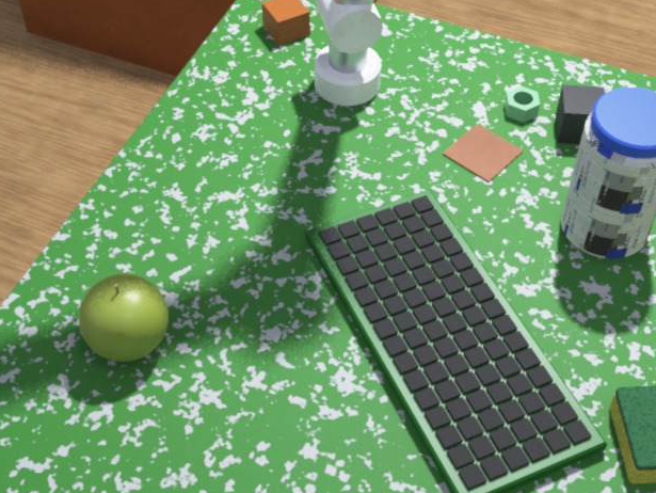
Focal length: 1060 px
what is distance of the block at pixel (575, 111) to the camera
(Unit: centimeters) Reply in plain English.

The block at pixel (575, 111) is at a depth of 104.4 centimetres.

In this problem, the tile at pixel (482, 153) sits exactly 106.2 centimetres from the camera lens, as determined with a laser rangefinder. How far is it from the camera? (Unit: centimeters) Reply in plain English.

The distance between the lens and the tile at pixel (482, 153) is 106.2 centimetres.

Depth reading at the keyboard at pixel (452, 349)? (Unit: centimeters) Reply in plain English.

The range from the camera to the keyboard at pixel (452, 349) is 89.3 centimetres.

